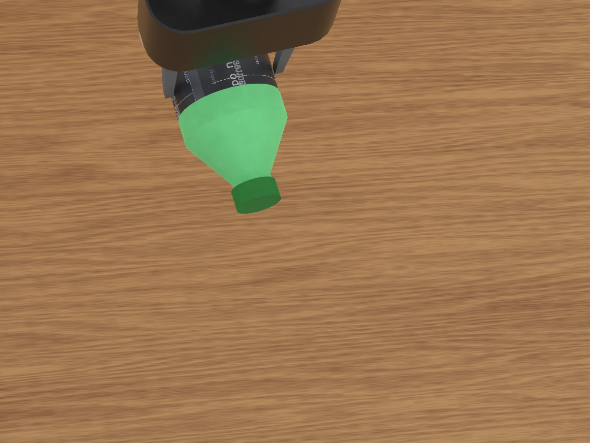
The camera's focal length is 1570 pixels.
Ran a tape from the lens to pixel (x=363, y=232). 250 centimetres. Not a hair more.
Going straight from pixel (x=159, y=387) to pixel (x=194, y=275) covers 18.5 centimetres.
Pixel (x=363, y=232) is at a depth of 250 centimetres.
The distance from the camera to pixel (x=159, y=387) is 237.8 centimetres.
